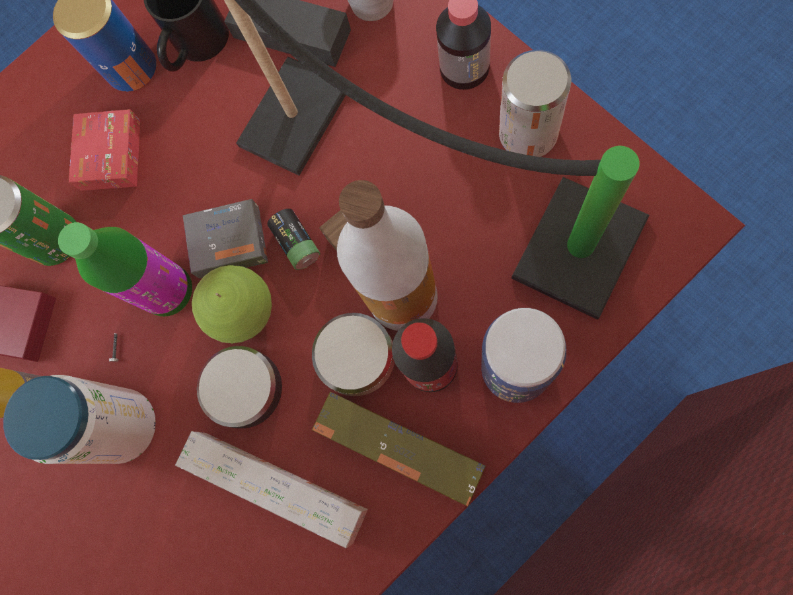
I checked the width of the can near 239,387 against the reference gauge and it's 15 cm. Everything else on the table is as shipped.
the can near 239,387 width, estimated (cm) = 15
